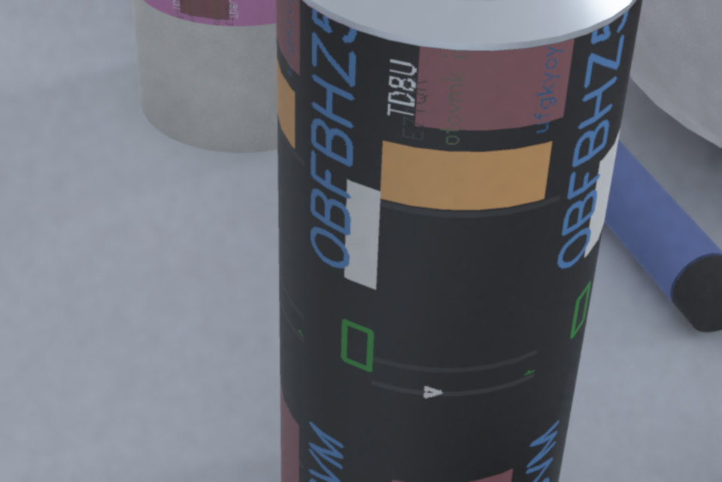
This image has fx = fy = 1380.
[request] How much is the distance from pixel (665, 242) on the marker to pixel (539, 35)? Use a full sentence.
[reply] The Euclidean distance from pixel (665, 242) on the marker to pixel (539, 35) measures 16.5 centimeters.
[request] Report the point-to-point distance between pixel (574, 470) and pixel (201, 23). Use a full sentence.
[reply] Going straight from pixel (574, 470) to pixel (201, 23) covers 15.1 centimeters.
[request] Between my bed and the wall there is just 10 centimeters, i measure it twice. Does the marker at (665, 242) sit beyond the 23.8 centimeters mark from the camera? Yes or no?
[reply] Yes.
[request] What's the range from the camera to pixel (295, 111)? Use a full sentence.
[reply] The z-distance from the camera to pixel (295, 111) is 20 centimeters.
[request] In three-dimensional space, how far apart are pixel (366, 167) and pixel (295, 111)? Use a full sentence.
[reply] Measured point to point, pixel (366, 167) and pixel (295, 111) are 1.5 centimeters apart.
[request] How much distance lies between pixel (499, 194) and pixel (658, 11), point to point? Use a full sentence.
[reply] In the real scene, pixel (499, 194) and pixel (658, 11) are separated by 24.2 centimeters, point to point.
